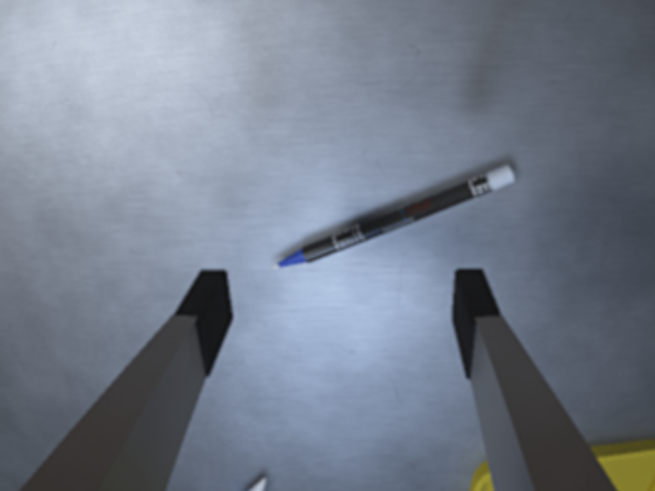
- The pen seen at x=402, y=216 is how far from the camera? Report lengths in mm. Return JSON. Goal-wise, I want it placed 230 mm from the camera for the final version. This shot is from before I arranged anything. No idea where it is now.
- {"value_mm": 228}
